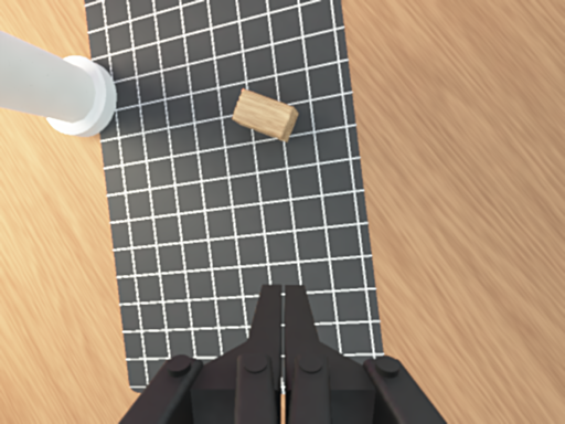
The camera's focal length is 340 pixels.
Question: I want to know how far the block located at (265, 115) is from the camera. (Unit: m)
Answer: 0.334 m

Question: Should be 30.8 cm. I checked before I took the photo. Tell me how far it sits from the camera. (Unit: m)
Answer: 0.308 m

